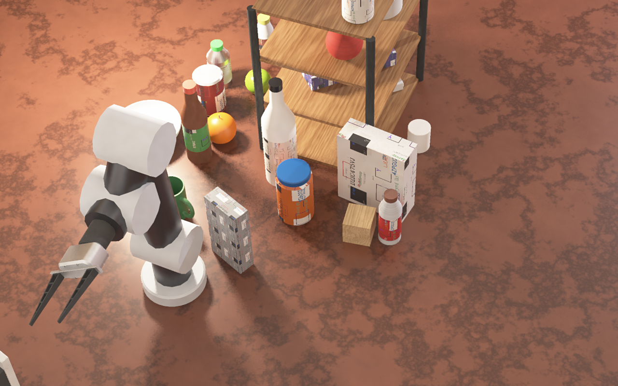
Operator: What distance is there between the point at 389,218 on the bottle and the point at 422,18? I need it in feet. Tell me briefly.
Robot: roughly 1.8 feet
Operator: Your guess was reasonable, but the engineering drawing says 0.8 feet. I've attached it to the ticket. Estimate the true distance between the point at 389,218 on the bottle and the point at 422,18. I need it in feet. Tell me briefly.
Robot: It's 0.8 feet.
